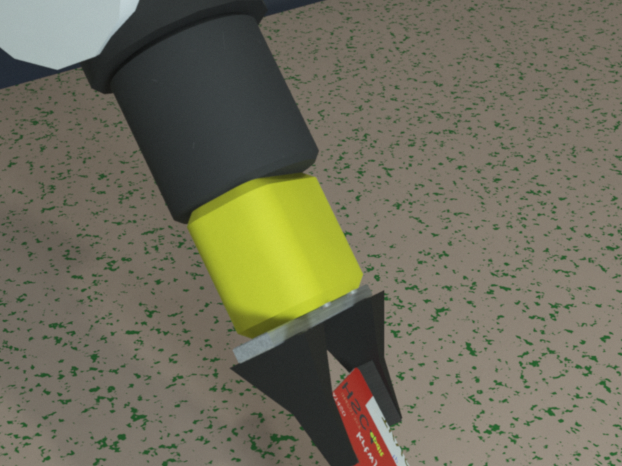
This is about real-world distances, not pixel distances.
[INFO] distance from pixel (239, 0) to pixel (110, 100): 0.556 m.
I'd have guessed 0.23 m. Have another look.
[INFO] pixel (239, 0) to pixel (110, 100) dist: 0.556 m.
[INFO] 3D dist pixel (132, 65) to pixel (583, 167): 0.516 m.
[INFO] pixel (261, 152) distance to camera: 0.432 m.
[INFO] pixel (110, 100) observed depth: 0.975 m.
